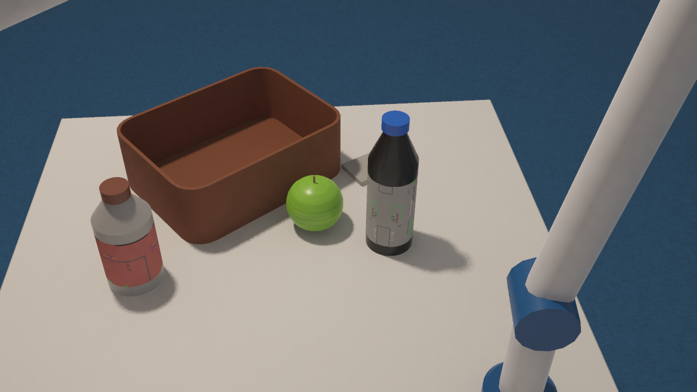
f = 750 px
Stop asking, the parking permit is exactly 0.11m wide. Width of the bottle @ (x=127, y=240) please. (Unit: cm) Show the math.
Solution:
Depth ≈ 79.6 cm
Edges: (97, 244), (154, 228)
Size in the image = √((154 − 97)² + (244 − 228)²) = 59 px
True size = depth × size in the image ÷ focal length = 79.6 × 59 ÷ 750 = 6.3 cm
